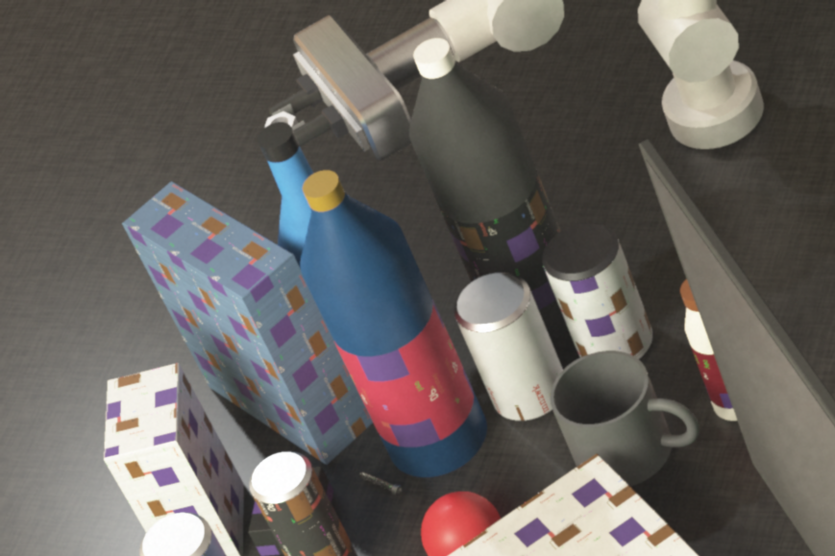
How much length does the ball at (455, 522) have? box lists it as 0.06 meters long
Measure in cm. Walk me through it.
Actual size ≈ 6.0 cm (given)
Answer: 6.0 cm
